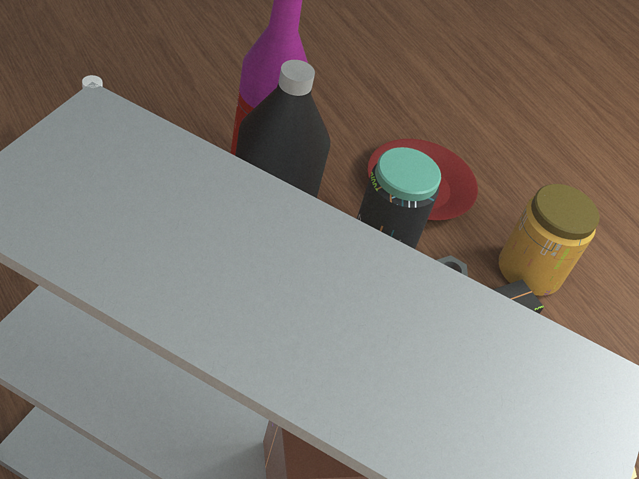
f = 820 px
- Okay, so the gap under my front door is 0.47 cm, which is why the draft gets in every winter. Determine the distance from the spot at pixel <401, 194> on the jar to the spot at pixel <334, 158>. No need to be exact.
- About 25 cm.
